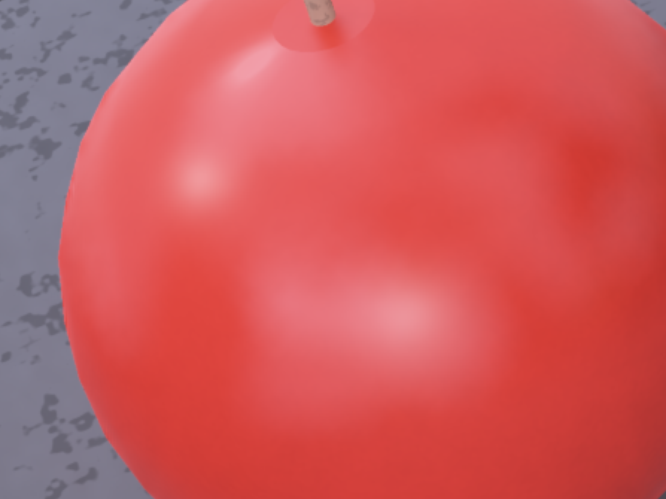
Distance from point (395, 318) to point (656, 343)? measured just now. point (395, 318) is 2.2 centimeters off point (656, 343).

2.2 centimeters

